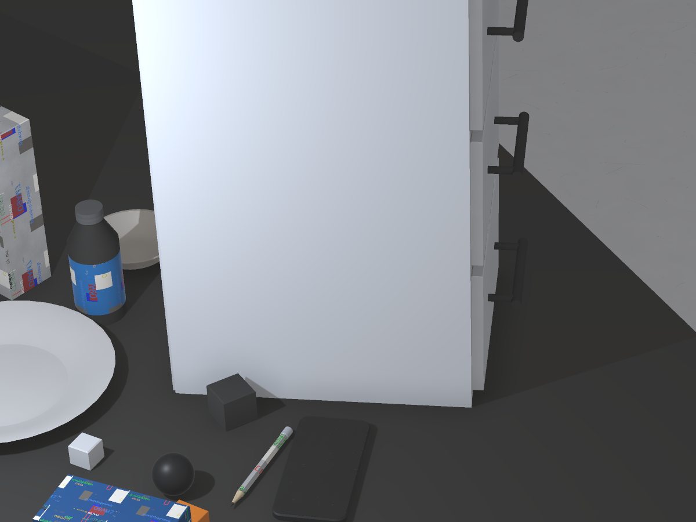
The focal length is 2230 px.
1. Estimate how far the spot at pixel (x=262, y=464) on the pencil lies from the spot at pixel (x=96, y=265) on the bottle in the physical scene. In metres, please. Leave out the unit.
0.32
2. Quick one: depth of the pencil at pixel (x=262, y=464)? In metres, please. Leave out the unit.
2.23
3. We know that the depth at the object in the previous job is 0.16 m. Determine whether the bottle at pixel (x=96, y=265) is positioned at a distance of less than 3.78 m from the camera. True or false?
True
